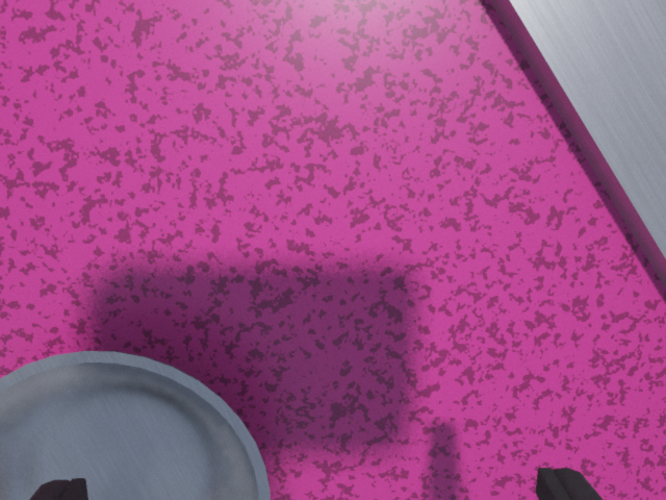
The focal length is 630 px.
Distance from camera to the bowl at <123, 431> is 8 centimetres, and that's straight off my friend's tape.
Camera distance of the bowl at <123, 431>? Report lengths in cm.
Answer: 8 centimetres
